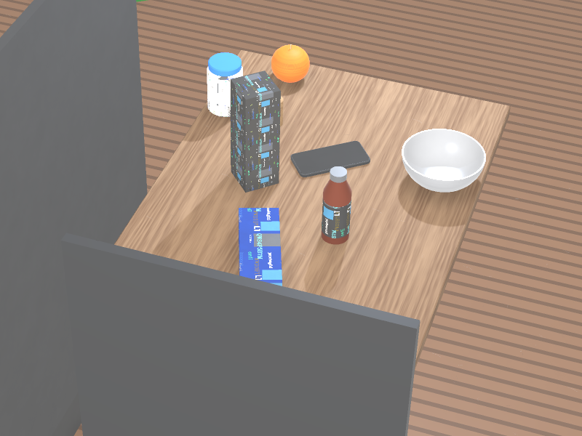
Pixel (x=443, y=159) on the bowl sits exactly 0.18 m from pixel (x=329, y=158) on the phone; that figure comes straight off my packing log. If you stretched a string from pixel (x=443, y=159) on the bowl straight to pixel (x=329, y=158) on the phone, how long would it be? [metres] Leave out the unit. 0.18
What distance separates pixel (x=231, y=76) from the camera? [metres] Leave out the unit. 2.3
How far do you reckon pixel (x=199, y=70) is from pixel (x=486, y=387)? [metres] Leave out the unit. 1.24
